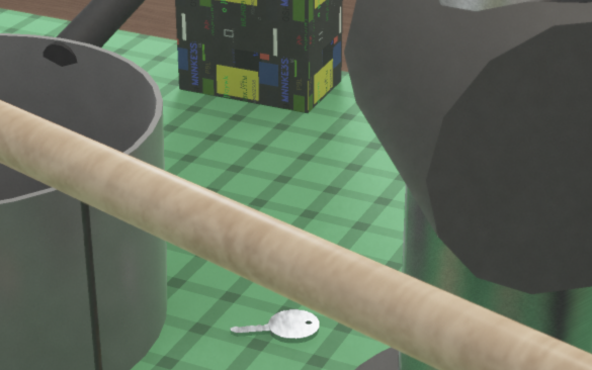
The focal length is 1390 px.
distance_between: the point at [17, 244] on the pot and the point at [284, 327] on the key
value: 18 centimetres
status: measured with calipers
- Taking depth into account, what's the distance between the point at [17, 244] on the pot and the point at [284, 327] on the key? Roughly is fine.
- 18 centimetres
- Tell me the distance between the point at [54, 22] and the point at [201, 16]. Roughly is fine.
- roughly 22 centimetres
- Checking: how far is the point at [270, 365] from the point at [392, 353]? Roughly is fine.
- roughly 9 centimetres
